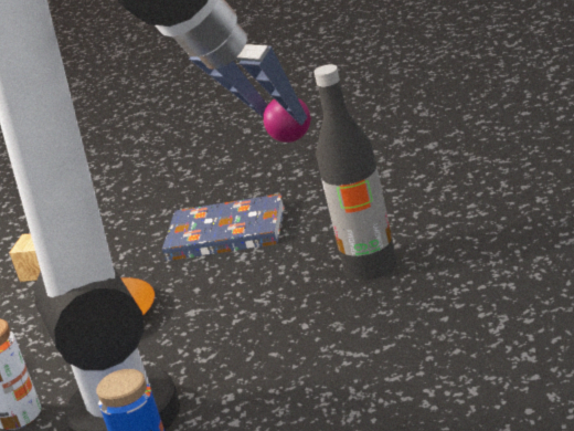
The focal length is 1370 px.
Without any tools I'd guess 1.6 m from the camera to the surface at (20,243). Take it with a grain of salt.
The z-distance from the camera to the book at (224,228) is 2.07 m.
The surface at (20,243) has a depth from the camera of 2.11 m.
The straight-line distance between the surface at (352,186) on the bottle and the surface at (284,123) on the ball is 0.23 m.
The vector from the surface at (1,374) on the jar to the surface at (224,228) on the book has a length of 0.48 m.
